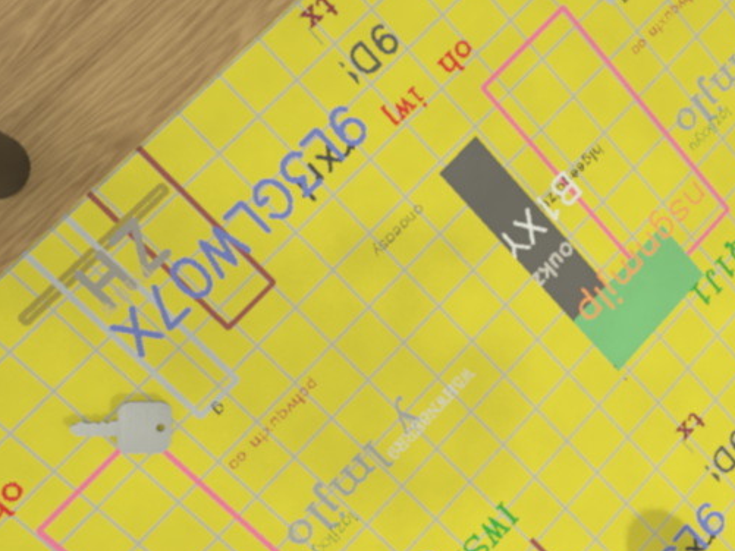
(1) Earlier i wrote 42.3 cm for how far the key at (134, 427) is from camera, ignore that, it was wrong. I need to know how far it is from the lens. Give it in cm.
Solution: 34.2 cm
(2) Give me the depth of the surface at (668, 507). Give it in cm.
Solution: 41.8 cm
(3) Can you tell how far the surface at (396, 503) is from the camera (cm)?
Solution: 37.9 cm
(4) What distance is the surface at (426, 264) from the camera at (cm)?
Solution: 37.6 cm
